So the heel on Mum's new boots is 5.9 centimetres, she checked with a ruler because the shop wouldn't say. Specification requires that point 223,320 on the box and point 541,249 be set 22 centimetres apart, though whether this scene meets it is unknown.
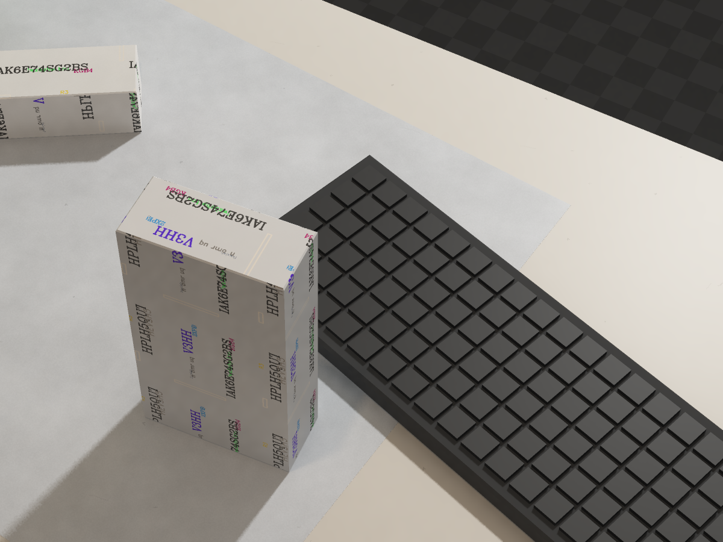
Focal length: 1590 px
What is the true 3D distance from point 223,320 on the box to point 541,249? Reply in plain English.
Approximately 27.9 centimetres.
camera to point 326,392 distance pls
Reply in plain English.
About 95.6 centimetres from the camera.
